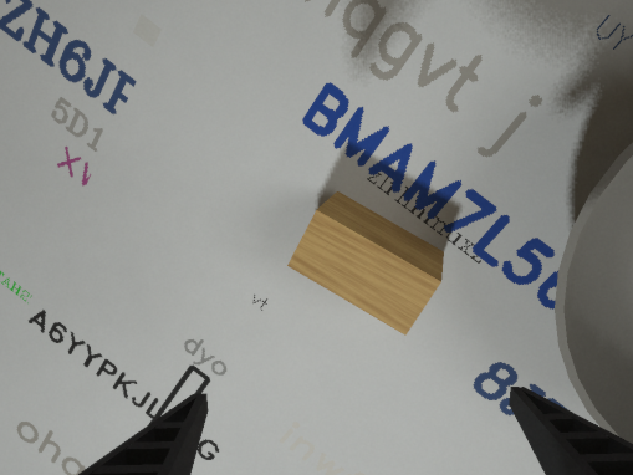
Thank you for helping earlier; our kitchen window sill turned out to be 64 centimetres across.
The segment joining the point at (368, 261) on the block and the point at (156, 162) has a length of 12.5 centimetres.
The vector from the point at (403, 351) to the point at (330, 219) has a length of 8.9 centimetres.
